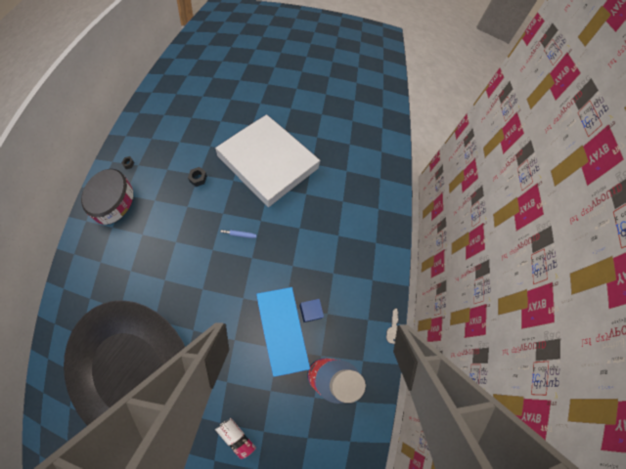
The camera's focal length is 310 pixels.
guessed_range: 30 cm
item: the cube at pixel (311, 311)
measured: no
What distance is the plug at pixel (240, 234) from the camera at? Depth: 42.1 cm.
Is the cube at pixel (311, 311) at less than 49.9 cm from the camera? yes
